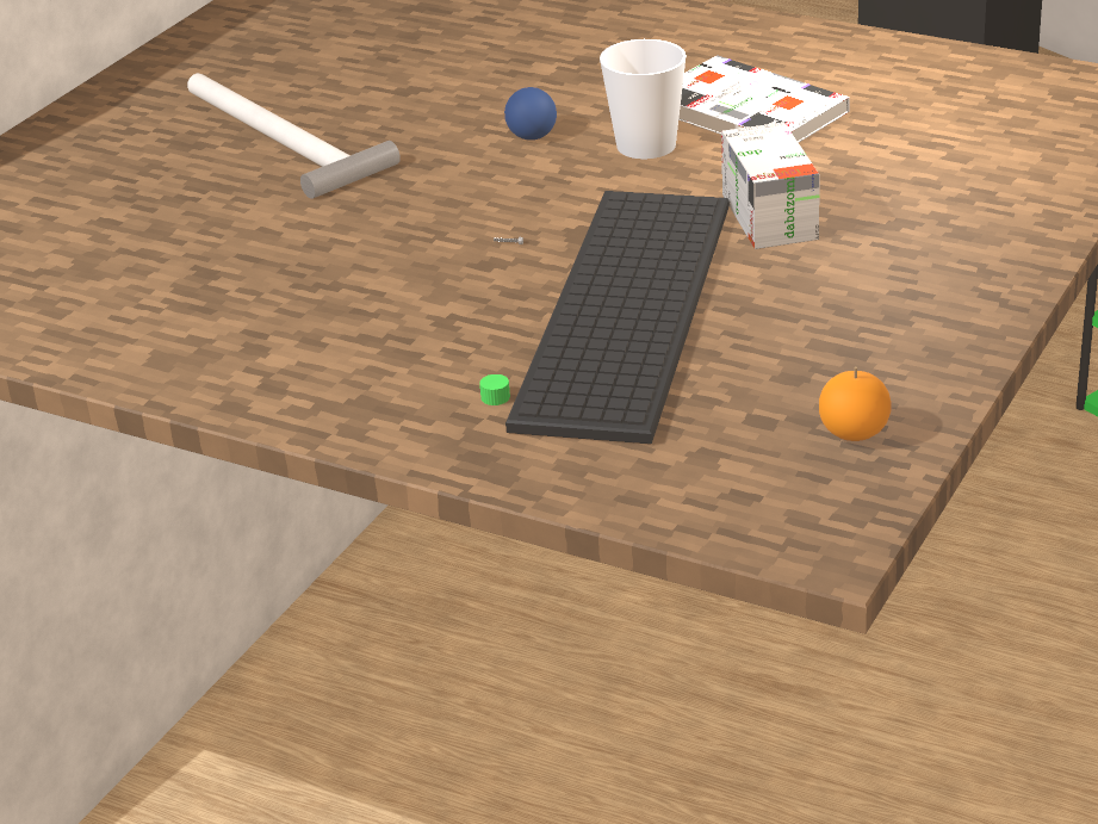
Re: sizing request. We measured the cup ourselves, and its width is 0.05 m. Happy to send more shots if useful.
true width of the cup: 0.05 m.
